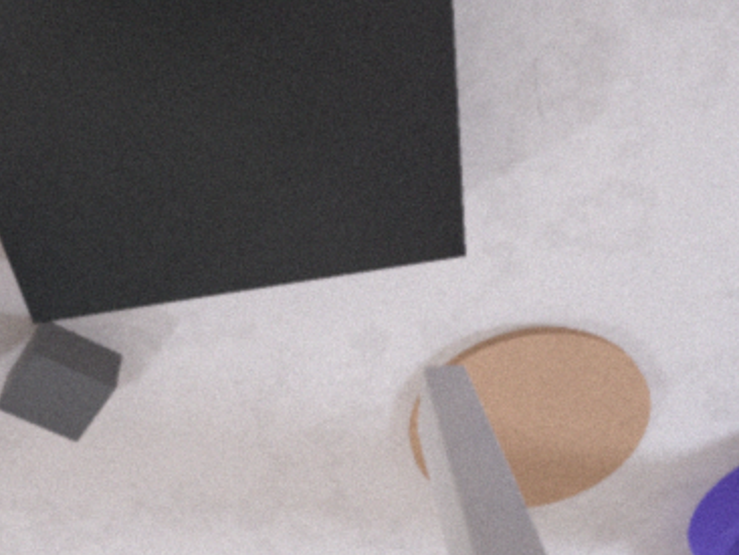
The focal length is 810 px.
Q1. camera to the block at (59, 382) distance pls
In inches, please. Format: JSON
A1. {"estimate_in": 10.1}

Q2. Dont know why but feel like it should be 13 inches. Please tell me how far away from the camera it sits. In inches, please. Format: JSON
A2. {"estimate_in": 10.1}

